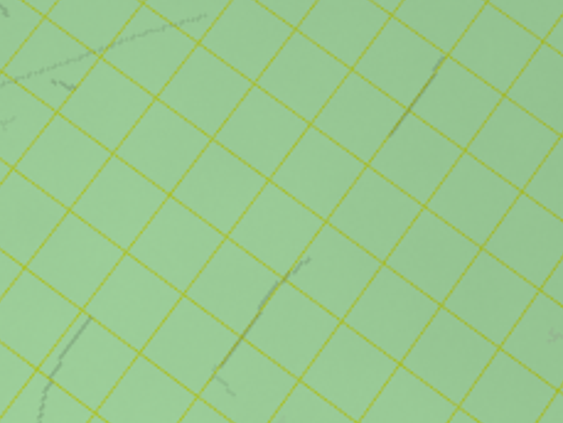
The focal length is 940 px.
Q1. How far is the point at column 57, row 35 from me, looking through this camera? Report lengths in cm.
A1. 16.1 cm

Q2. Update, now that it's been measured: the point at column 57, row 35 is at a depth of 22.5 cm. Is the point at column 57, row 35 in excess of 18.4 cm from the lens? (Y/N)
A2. Y

